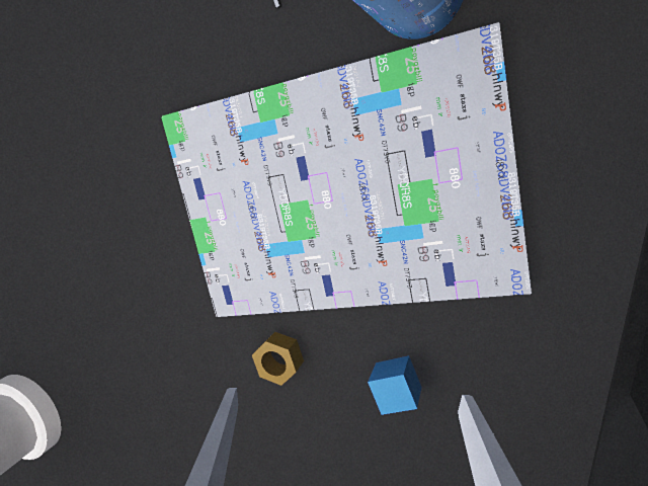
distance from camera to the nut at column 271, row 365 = 0.35 metres
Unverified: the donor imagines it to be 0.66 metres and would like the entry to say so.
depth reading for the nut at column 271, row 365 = 0.35 metres
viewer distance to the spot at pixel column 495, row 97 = 0.25 metres
